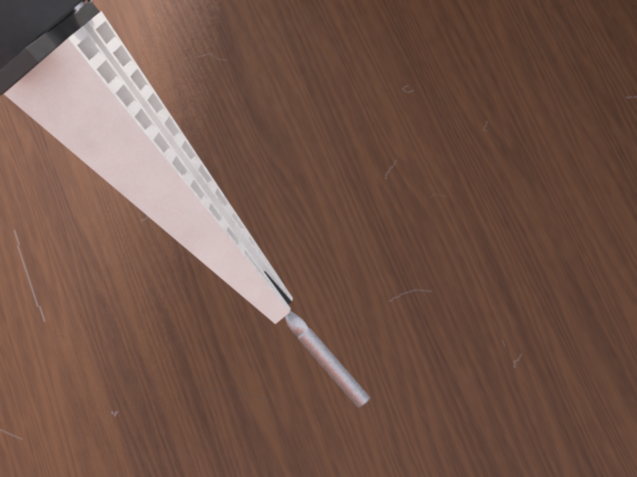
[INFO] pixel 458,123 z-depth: 964 mm
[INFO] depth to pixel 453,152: 956 mm
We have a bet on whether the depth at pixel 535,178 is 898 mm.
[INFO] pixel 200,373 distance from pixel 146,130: 247 mm
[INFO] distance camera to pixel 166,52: 988 mm
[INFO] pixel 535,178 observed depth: 947 mm
